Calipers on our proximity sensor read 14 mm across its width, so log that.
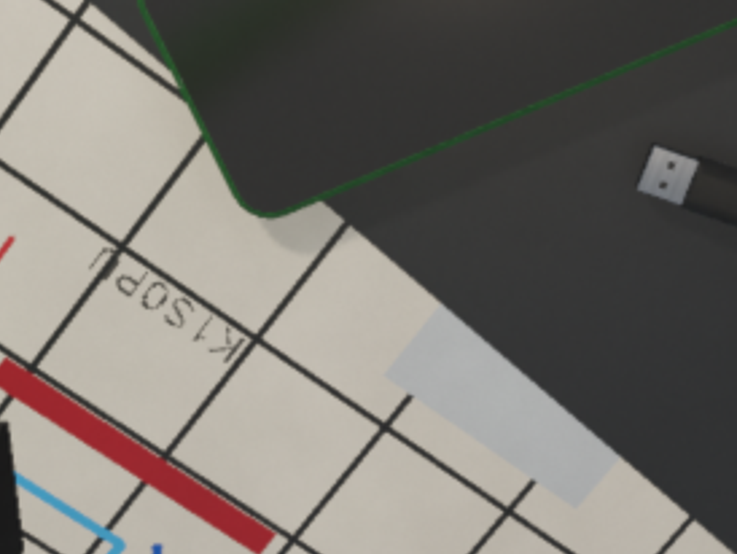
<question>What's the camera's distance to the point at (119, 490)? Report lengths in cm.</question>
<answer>37.9 centimetres.</answer>
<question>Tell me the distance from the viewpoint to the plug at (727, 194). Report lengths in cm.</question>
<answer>33.1 centimetres.</answer>
